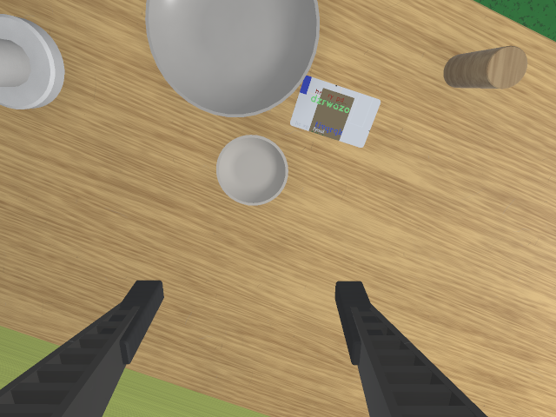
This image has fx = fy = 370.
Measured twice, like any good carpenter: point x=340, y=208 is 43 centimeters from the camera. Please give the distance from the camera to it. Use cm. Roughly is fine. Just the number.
43
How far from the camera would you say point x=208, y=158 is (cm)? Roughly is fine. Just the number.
41
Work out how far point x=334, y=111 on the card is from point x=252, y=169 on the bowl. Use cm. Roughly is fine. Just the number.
11
